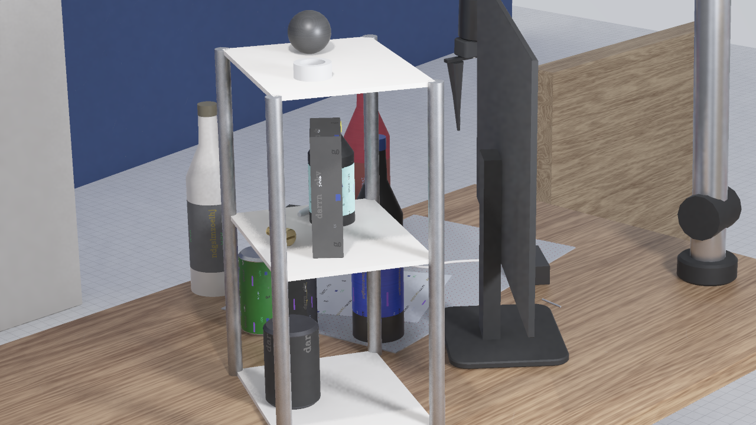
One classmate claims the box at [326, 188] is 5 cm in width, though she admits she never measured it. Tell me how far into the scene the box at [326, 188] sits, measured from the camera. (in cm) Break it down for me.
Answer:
Real size ≈ 3.9 cm
Opposite edges: (310, 188), (341, 187)
Apparent size = sqrt((341 - 310)^2 + (188 - 187)^2) = 31 px
Focal length ≈ 1810 px
Distance = focal length * real size / apparent size = 1810 * 3.9 / 31 = 227.7 cm
